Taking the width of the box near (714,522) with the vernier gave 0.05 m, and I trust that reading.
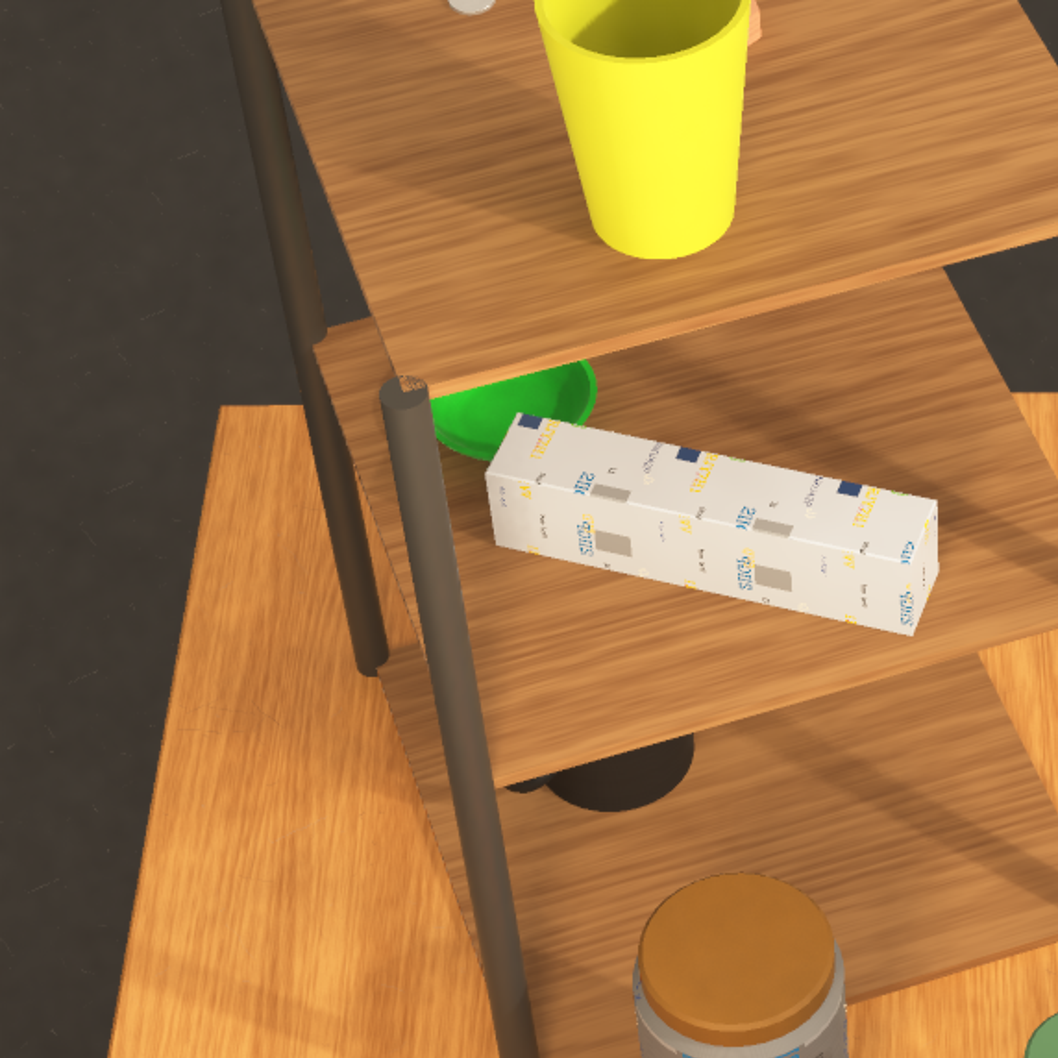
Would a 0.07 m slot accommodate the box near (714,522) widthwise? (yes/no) yes
